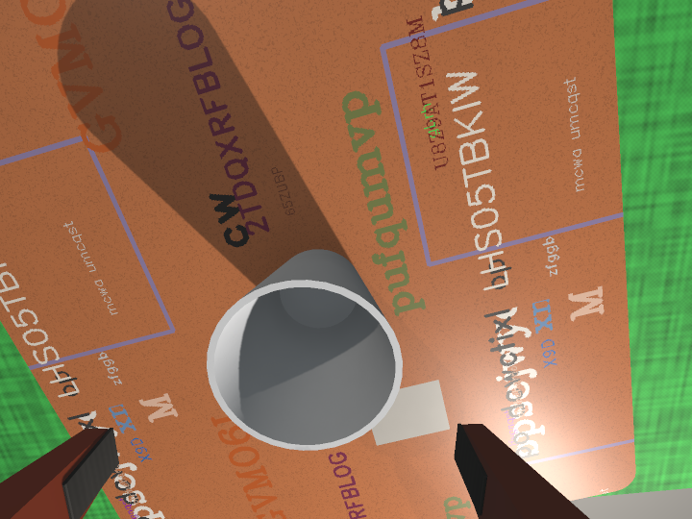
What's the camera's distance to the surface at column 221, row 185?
217 mm

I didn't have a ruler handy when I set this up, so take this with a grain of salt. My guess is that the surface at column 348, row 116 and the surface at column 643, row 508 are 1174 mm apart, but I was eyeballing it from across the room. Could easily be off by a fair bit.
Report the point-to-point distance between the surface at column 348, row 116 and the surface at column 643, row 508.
2173 mm

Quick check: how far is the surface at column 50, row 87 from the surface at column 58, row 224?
79 mm

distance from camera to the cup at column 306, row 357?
212 mm

